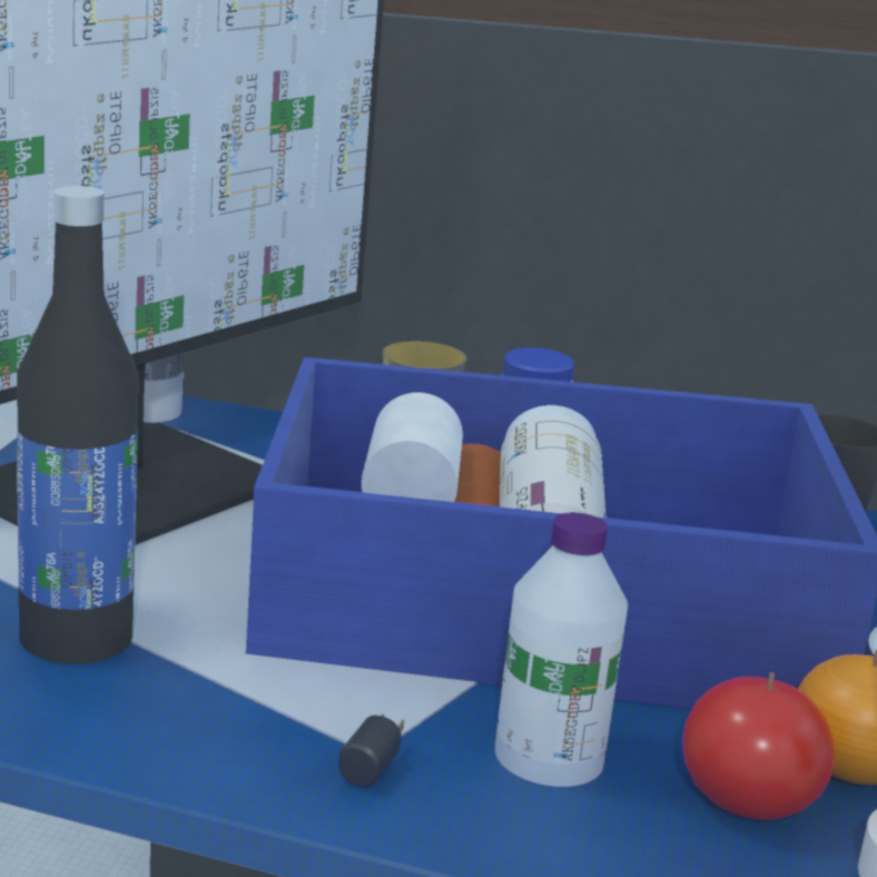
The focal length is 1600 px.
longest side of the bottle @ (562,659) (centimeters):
16.1
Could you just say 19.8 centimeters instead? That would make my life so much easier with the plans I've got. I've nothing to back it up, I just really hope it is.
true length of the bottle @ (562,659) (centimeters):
16.1
